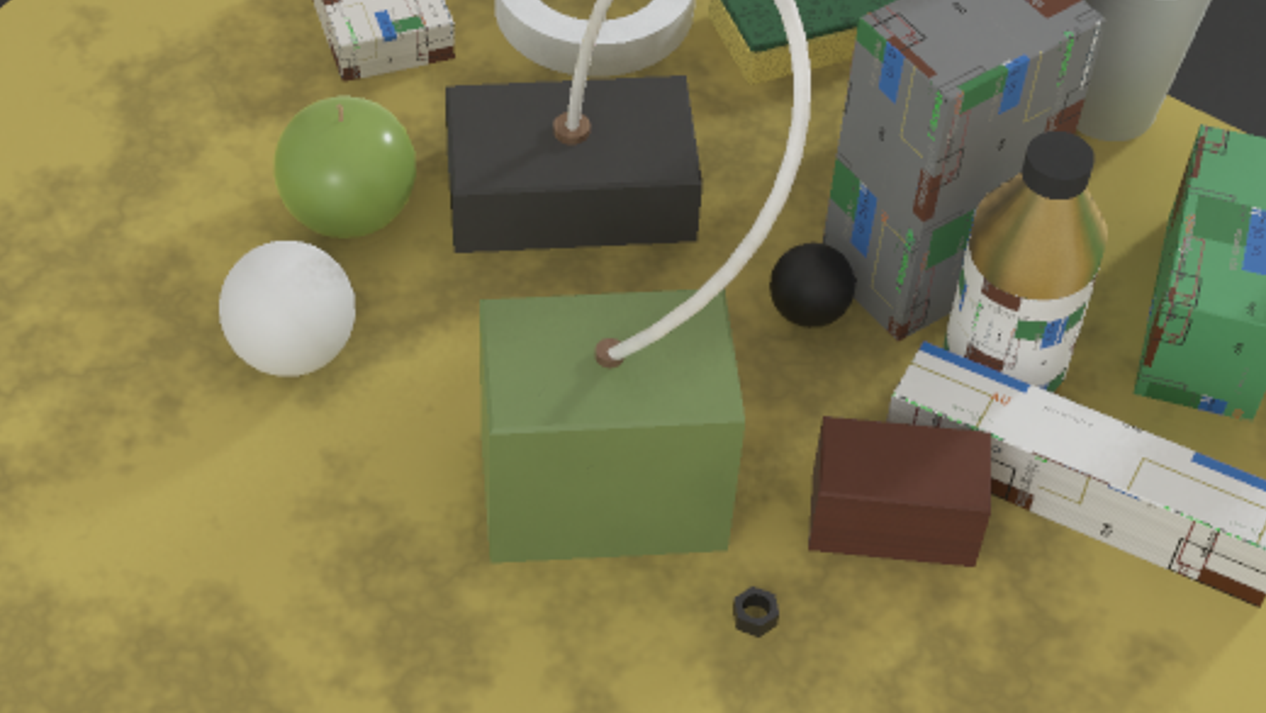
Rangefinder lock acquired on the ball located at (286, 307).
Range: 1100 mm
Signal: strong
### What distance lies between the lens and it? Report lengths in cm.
110

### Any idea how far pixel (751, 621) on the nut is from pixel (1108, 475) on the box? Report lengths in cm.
17.8

